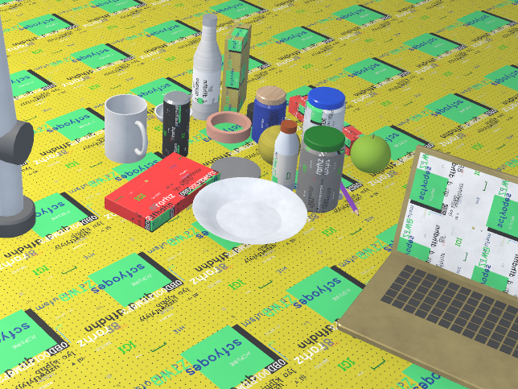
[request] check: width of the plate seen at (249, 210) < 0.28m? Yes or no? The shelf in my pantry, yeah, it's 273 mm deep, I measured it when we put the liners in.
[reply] Yes
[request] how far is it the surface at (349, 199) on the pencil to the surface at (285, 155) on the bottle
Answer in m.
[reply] 0.15
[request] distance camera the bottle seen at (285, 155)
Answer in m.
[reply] 1.76
